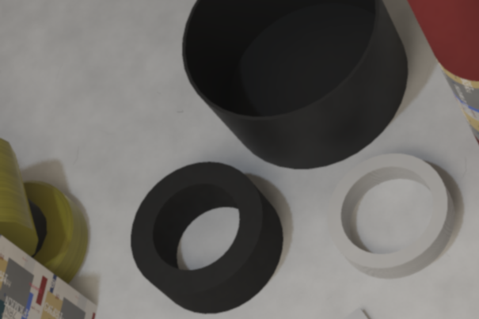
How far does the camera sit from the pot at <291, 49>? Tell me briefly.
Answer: Approximately 117.6 centimetres.
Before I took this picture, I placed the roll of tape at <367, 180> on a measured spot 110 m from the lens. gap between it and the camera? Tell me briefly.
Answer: Roughly 108.2 centimetres. The 110 m figure must have the wrong number or unit.
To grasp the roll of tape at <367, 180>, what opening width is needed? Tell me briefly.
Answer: Looks like 9.7 centimetres.
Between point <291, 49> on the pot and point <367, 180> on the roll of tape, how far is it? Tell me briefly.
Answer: About 16.2 centimetres, straight-line.
